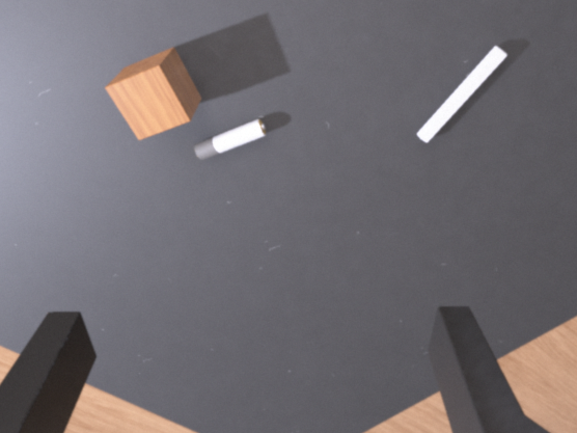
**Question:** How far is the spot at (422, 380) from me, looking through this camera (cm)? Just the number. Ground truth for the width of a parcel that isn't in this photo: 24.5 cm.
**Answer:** 43.1

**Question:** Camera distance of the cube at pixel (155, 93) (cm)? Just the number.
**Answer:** 24

